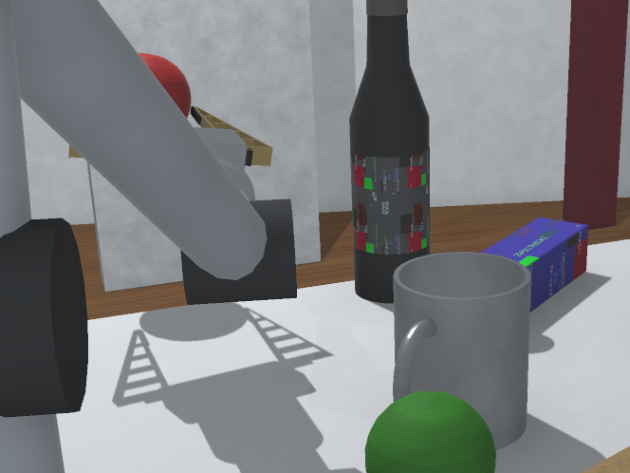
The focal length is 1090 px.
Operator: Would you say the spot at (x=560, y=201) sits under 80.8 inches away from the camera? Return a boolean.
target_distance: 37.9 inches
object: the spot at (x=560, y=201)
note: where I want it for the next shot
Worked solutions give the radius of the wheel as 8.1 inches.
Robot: False.
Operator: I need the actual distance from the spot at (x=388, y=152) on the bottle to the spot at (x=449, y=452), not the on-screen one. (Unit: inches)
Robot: 12.9 inches.
